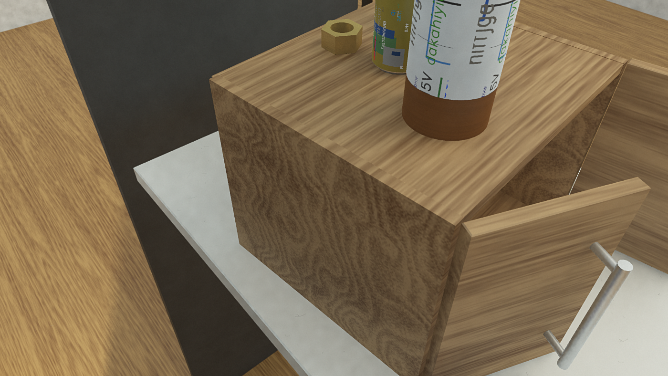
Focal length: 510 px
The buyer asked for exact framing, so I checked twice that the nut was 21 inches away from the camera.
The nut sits 21 inches from the camera.
